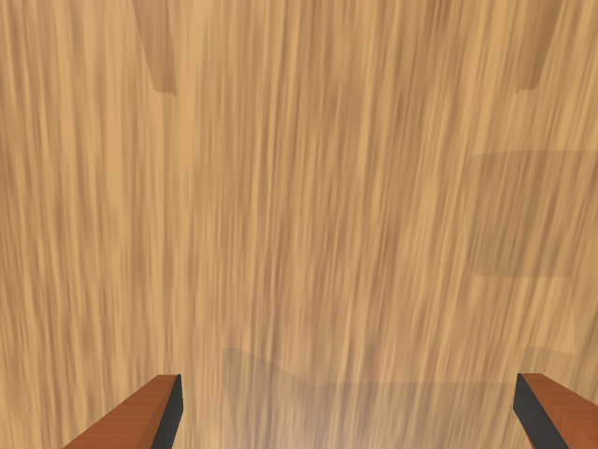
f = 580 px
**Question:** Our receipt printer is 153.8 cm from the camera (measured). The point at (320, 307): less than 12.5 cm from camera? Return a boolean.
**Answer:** False

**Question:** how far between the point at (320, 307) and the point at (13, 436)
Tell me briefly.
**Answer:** The point at (320, 307) and the point at (13, 436) are 9.7 cm apart.

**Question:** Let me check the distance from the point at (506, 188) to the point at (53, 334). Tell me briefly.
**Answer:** The straight-line distance between the point at (506, 188) and the point at (53, 334) is 12.2 cm.

